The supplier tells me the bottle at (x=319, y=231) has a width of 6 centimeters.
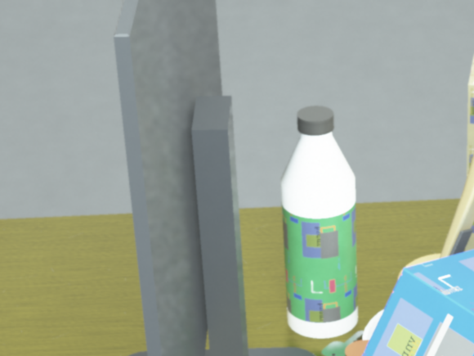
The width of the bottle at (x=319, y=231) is 6 centimeters.
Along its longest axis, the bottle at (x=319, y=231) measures 20.3 centimeters.
